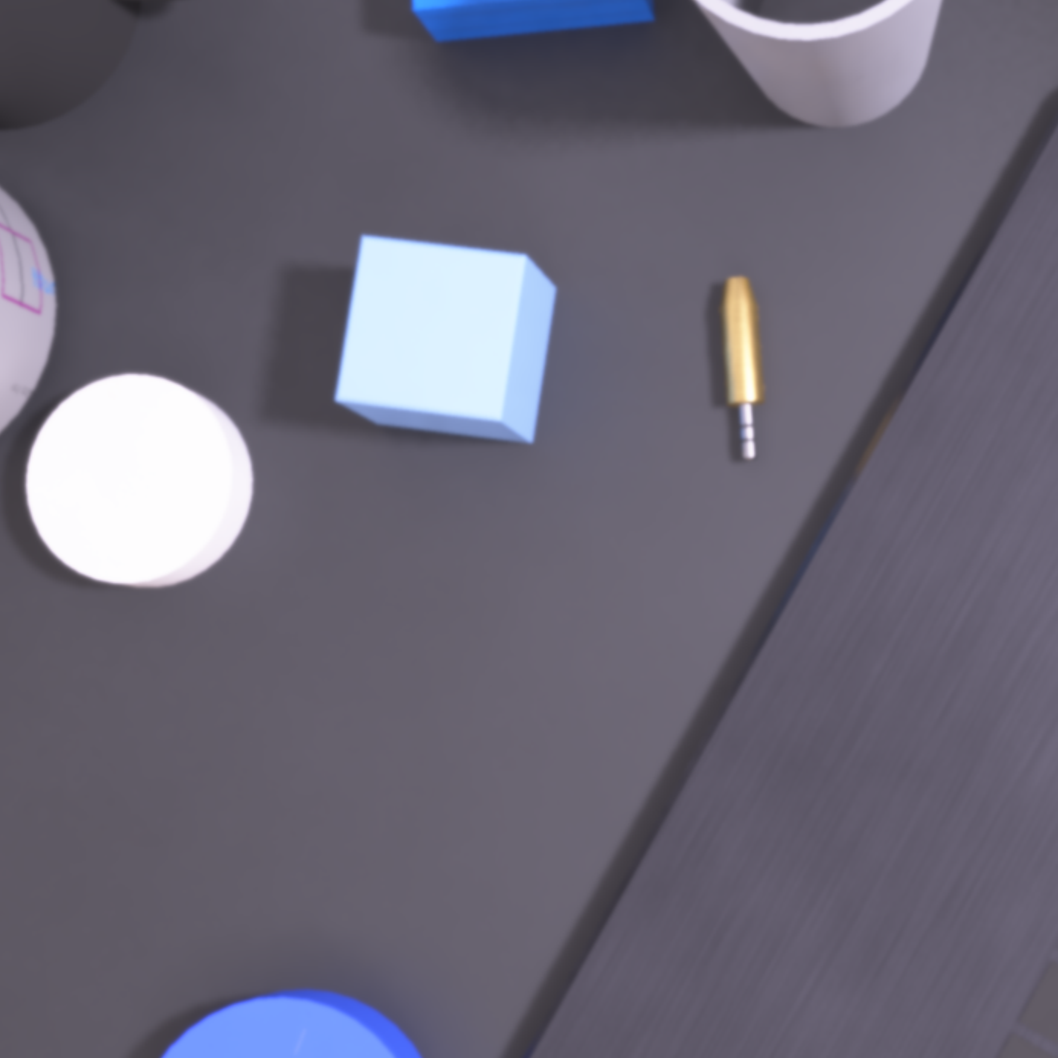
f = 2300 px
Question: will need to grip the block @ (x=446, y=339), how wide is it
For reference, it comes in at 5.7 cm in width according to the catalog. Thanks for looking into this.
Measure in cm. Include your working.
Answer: Real size: about 5.7 cm, as given
So the width is 5.7 cm.
